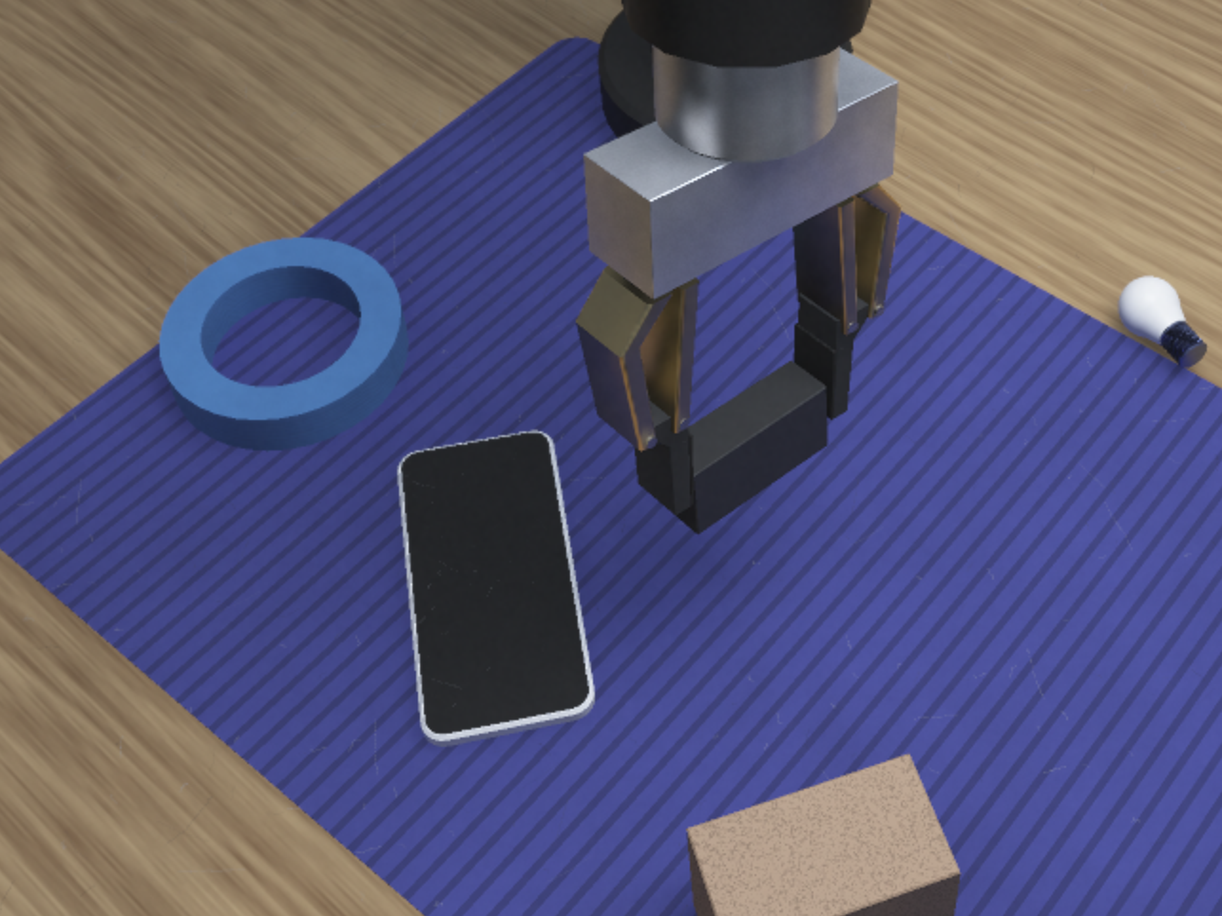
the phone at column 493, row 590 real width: 2.9 in
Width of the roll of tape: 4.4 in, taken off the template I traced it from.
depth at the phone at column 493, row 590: 32 in
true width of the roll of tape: 4.4 in
